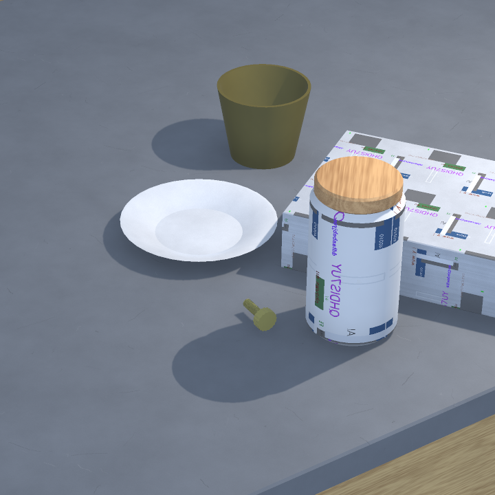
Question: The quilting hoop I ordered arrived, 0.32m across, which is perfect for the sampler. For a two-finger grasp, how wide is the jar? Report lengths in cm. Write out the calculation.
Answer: Distance ~ 145.3 cm
Edge pixels: (308, 249), (401, 252)
Size in the image = sqrt((401 - 308)**2 + (252 - 249)**2) = 93 px
Focal length ~ 1770 px
Physical size = distance * size in the image / focal length = 145.3 * 93 / 1770 = 7.6 cm
